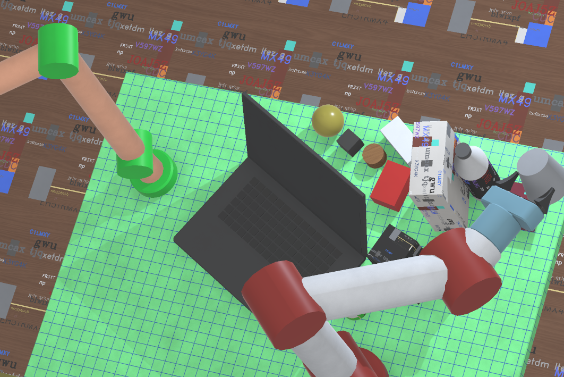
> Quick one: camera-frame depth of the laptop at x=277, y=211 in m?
Roughly 5.19 m
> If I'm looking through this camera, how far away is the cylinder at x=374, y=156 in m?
Roughly 5.15 m
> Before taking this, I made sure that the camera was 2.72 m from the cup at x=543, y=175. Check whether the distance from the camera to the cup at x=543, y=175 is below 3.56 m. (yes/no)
Yes
